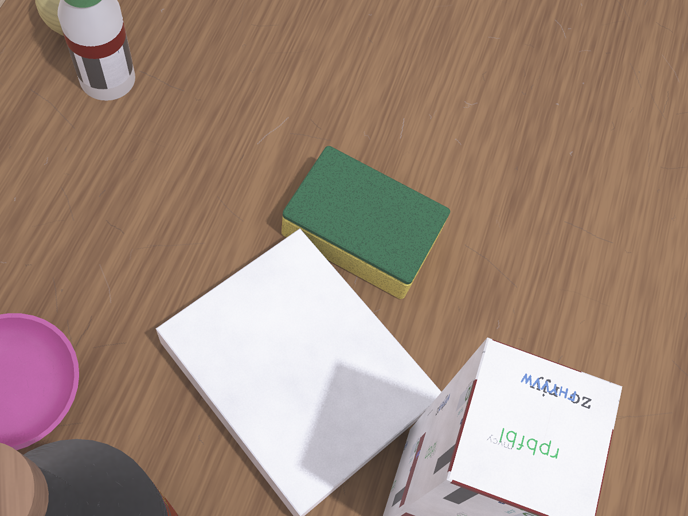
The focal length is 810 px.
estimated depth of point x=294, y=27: 67.5 centimetres
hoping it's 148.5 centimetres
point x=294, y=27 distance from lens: 67.5 centimetres
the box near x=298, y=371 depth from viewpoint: 52.4 centimetres
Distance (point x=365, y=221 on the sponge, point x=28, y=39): 31.3 centimetres
